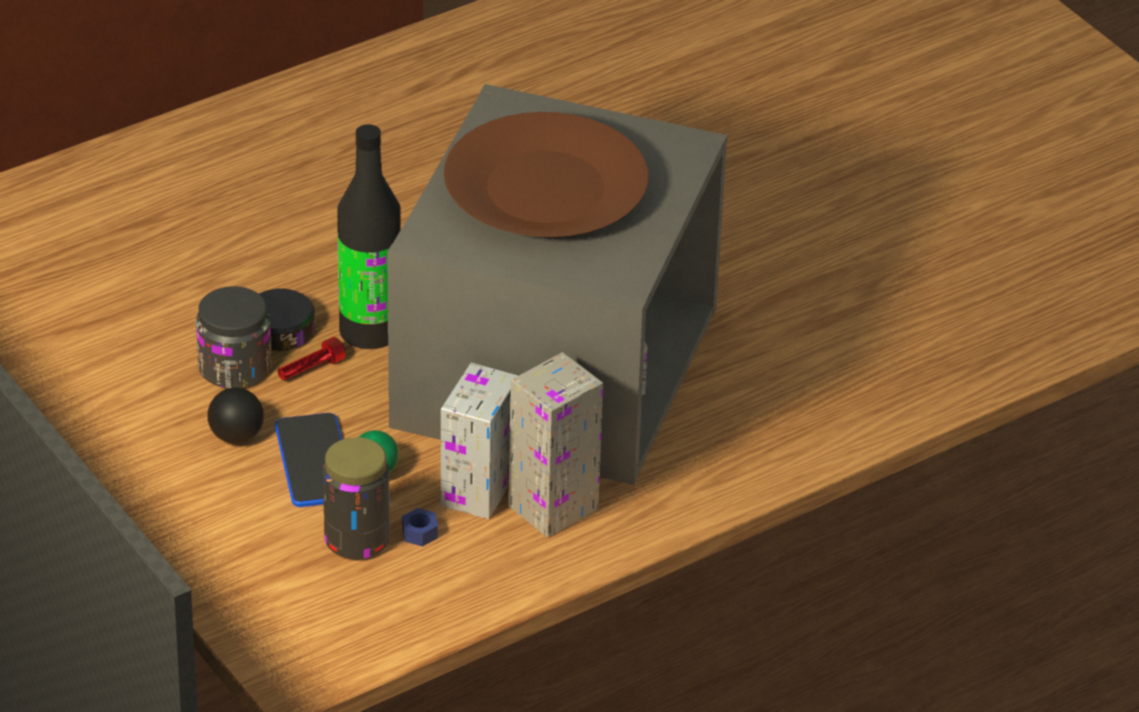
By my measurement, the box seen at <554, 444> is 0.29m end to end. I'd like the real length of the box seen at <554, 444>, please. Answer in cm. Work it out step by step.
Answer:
Real size: about 29.0 cm (from the question)
Answer: 29.0 cm
